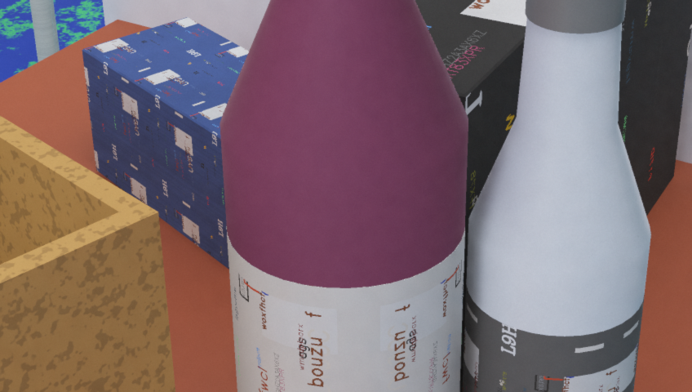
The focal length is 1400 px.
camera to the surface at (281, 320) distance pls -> The z-distance from the camera to the surface at (281, 320) is 42.7 centimeters.
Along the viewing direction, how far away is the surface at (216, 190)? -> The camera depth at the surface at (216, 190) is 67.8 centimeters.
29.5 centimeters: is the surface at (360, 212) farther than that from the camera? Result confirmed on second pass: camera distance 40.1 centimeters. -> yep
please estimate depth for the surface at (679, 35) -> The surface at (679, 35) has a depth from the camera of 70.4 centimeters.
